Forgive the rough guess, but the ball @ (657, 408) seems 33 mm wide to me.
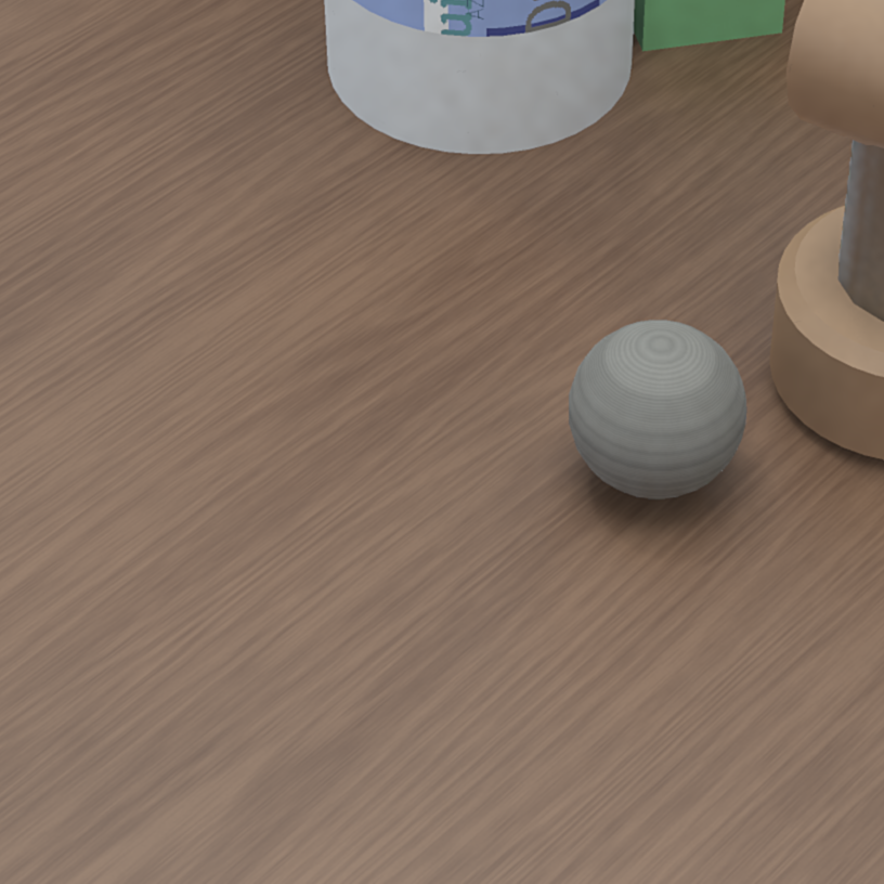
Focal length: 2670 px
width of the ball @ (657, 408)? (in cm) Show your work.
Distance ~ 63.0 cm
Edges: (573, 437), (741, 381)
Apparent size = sqrt((741 - 573)**2 + (437 - 381)**2) = 177 px
True size = distance * apparent size / focal length = 63.0 * 177 / 2670 = 4.2 cm
